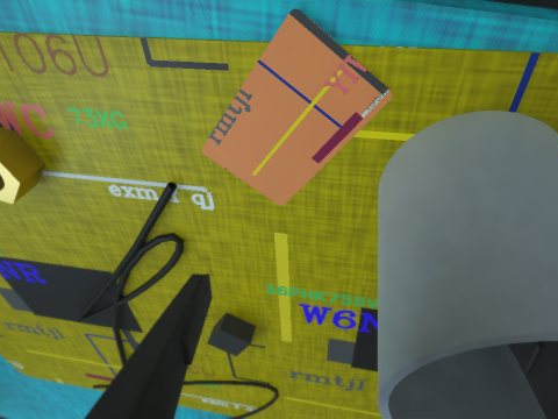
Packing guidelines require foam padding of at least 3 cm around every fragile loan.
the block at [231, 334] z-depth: 28 cm
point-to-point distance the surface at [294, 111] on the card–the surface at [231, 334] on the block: 19 cm
